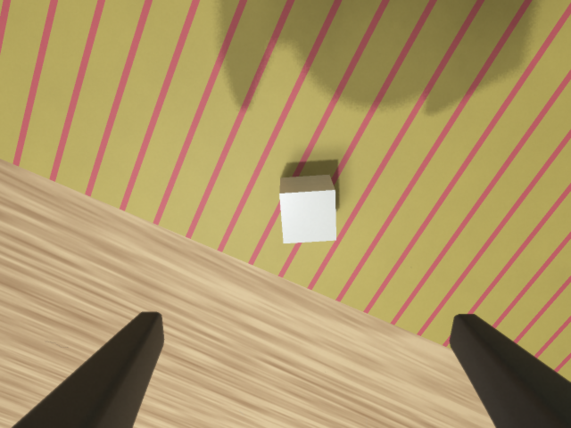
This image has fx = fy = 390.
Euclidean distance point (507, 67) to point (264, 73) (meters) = 0.136
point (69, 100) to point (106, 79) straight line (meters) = 0.026
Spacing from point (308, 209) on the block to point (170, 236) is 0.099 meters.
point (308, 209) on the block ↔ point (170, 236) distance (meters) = 0.099
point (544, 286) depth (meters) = 0.27
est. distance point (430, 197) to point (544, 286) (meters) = 0.11
